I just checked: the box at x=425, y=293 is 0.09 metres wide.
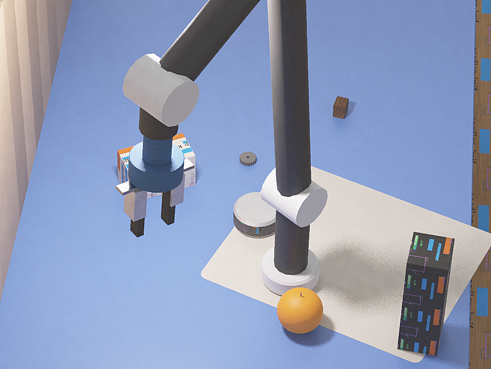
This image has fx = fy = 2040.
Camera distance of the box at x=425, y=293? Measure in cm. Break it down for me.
Physical span = 9.0 cm (your figure)
Endpoints: (403, 290), (446, 296)
Span in pixels = √((446 − 403)² + (296 − 290)²) = 43 px
Distance = focal length × physical span / span in pixels = 2040 × 9.0 / 43 = 427.0 cm
